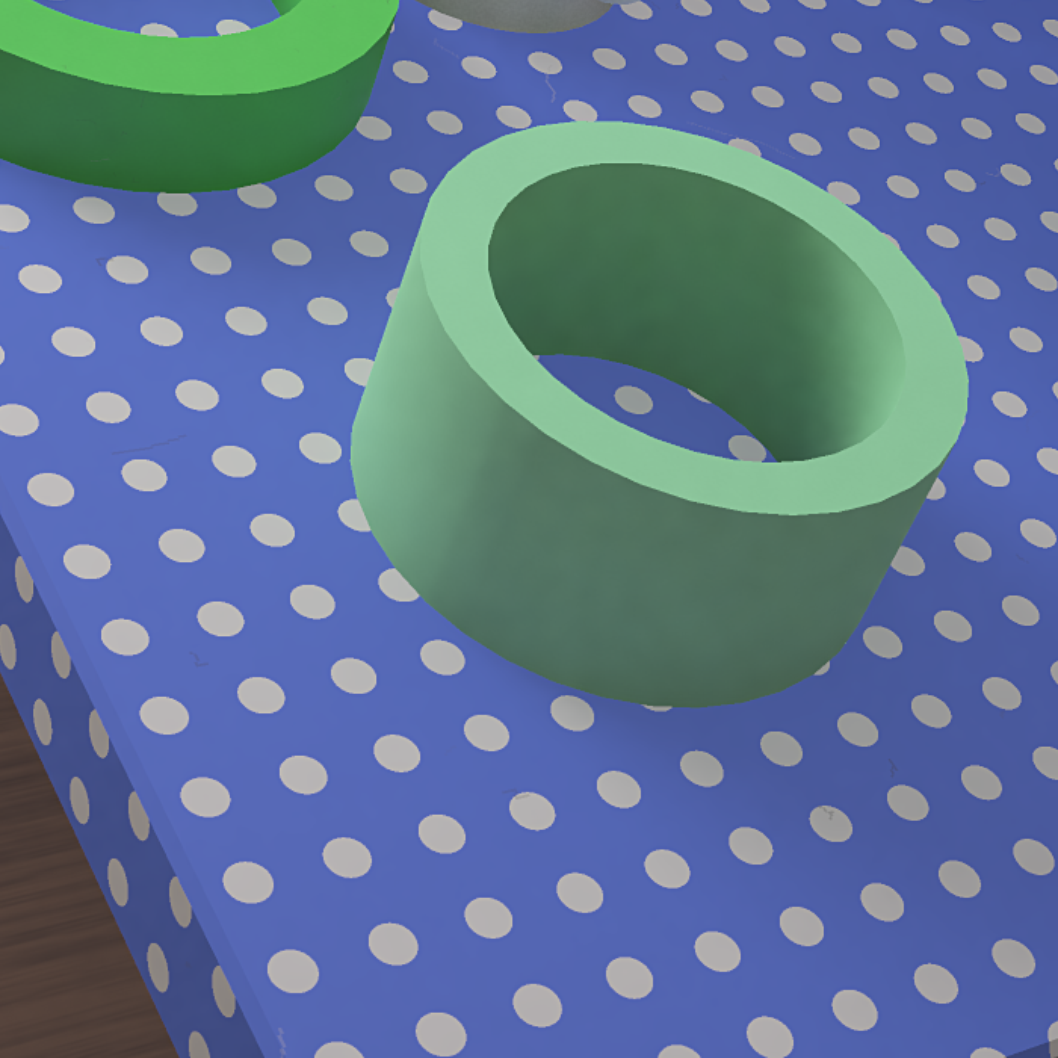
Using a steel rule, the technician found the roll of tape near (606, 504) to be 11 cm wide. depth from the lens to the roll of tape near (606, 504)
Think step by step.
Actual span = 11.0 cm (as stated)
Opposite edges: (387, 326), (919, 509)
Span in the image = √((919 − 387)² + (509 − 326)²) = 563 px
Focal length ≈ 2760 px
Distance from the camera = focal length × actual span ÷ span in the image = 2760 × 11.0 ÷ 563 = 53.9 cm
